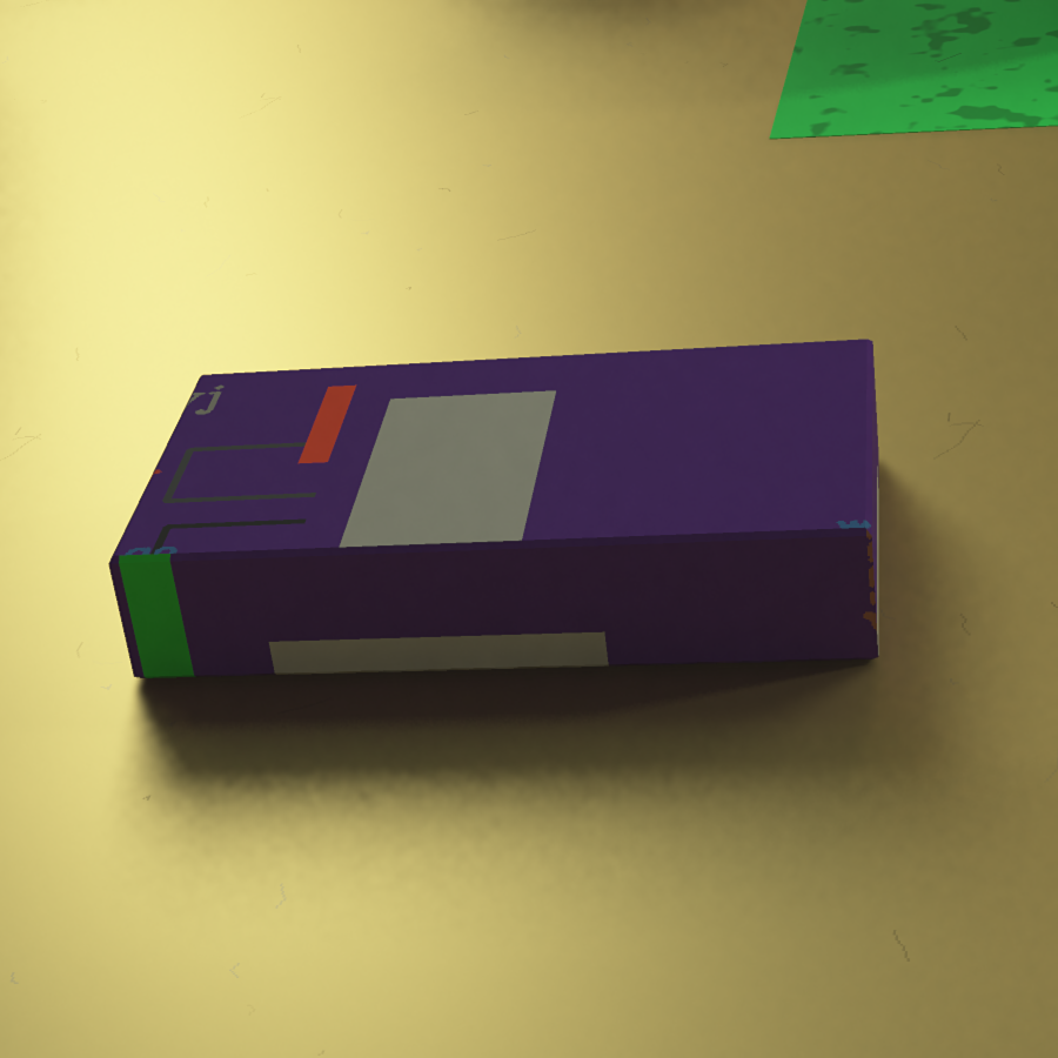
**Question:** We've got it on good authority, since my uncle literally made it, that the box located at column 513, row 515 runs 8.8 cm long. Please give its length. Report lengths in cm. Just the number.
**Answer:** 8.8

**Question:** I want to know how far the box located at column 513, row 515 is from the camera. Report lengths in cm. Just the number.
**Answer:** 29.5

